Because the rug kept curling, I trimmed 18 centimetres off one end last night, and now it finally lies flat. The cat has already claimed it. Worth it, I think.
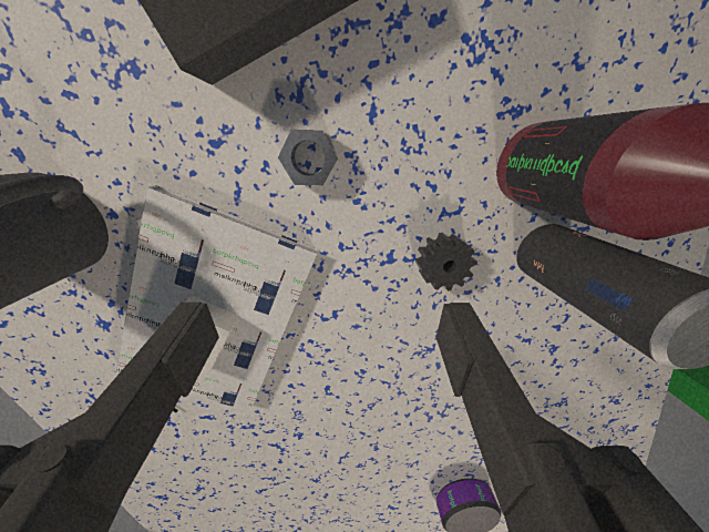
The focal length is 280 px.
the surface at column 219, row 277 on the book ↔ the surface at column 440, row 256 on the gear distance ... 19.5 centimetres.
